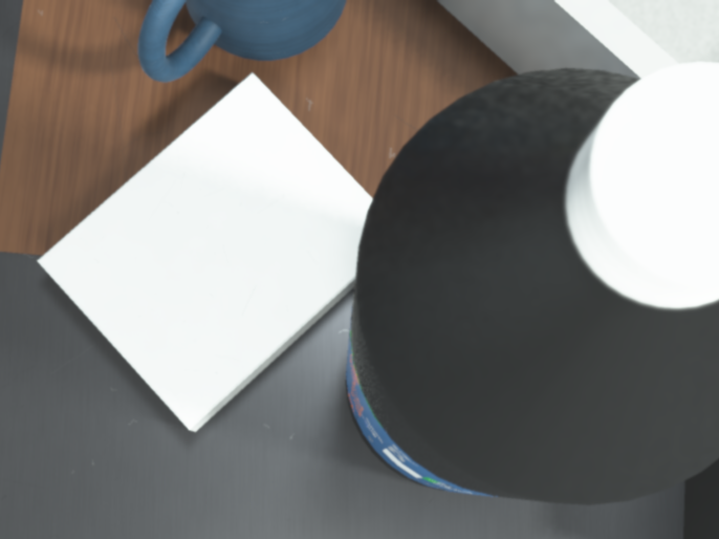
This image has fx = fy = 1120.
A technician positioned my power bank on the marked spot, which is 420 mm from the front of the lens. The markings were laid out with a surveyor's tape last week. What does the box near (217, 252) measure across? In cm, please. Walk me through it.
Depth ~ 43.9 cm
Edge pixels: (116, 346), (329, 154)
Apparent span = sqrt((329 - 116)**2 + (346 - 154)**2) = 287 px
Actual span = depth * apparent span / focal length = 43.9 * 287 / 1120 = 11.2 cm
